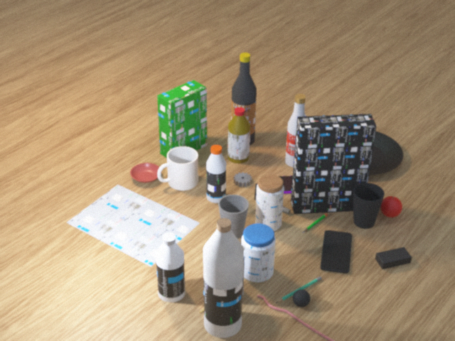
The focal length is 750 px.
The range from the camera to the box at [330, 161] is 2 meters.
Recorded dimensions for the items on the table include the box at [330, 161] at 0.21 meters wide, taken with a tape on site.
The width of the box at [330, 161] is 0.21 meters.
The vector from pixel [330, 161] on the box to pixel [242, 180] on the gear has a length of 0.31 meters.
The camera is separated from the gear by 2.25 meters.
